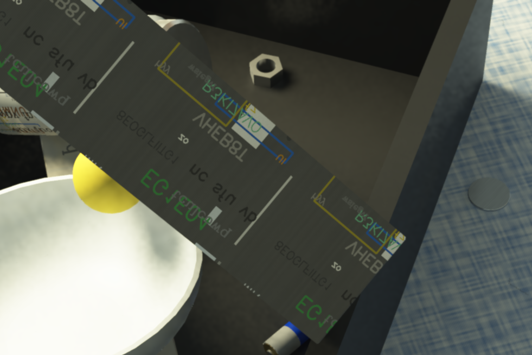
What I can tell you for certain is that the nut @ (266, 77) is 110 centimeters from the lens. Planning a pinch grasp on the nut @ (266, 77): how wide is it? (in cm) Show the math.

Distance from the camera = 110.0 cm (from the question)
Endpoints: (250, 72), (282, 70)
Size in the image = sqrt((282 - 250)^2 + (72 - 70)^2) = 32 px
Focal length: about 1400 px
Real size = distance from the camera * size in the image / focal length = 110.0 * 32 / 1400 = 2.5 cm
